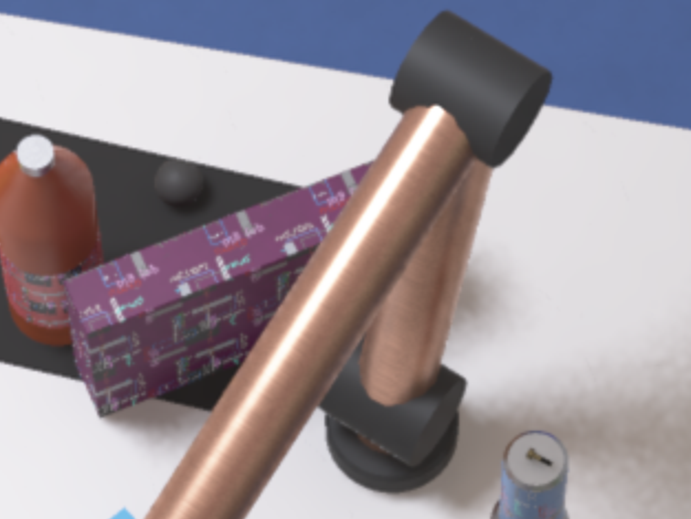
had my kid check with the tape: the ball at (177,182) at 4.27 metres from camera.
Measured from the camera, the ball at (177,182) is 4.27 metres away.
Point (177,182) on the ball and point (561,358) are 0.38 metres apart.
